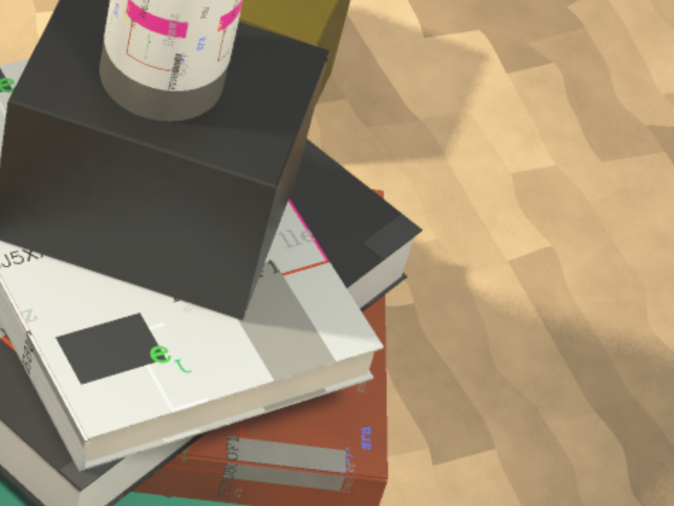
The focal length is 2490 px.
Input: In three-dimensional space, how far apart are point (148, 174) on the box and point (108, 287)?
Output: 2.3 in
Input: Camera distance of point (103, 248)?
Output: 34.3 in
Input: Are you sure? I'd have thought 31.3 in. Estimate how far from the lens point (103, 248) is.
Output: 34.3 in
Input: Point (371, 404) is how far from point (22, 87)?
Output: 7.5 in
